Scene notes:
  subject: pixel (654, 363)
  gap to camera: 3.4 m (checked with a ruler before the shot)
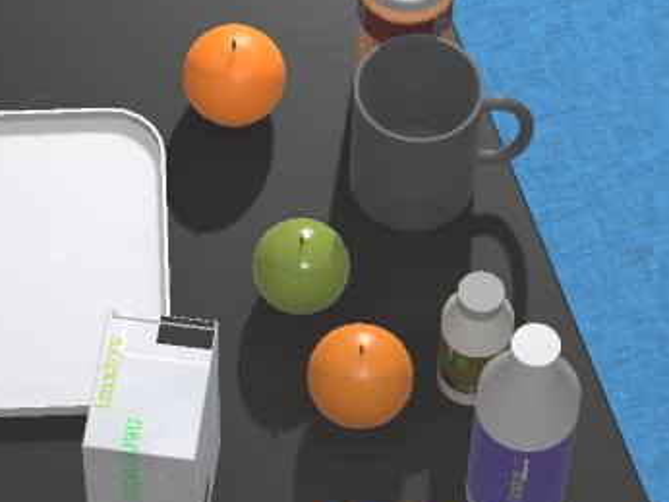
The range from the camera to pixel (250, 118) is 2.39 m.
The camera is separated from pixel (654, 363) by 3.4 m.
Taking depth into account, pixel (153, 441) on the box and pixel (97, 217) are 0.31 m apart.
